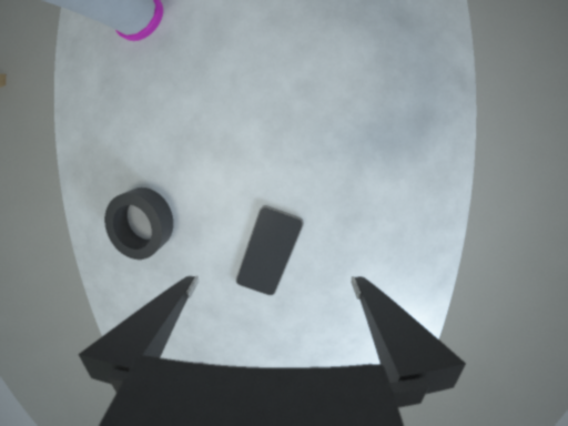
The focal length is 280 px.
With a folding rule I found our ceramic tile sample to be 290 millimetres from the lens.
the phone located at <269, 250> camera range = 455 millimetres.
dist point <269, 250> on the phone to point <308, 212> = 88 millimetres.
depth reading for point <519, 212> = 1316 millimetres.
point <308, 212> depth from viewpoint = 443 millimetres.
